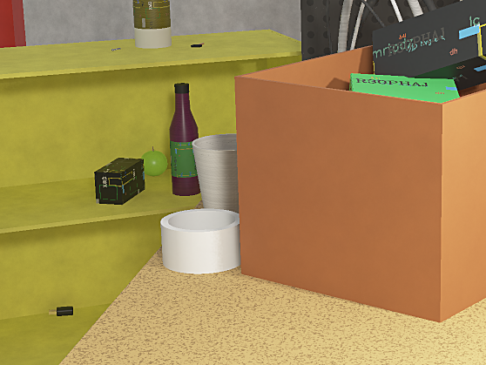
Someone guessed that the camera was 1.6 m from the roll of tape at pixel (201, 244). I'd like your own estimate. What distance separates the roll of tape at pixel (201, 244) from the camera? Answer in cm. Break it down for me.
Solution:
Actual size ≈ 8.6 cm
Edges: (162, 242), (239, 239)
Size in the image = √((239 − 162)² + (242 − 239)²) = 77 px
Focal length ≈ 1310 px
Distance from the camera = focal length × actual size ÷ size in the image = 1310 × 8.6 ÷ 77 = 146.3 cm
